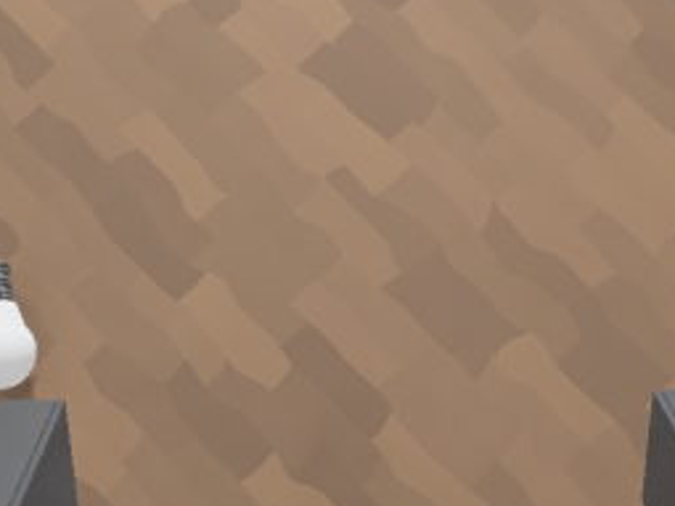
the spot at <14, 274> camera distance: 319 millimetres.
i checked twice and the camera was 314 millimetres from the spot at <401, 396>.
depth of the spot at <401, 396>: 314 millimetres.
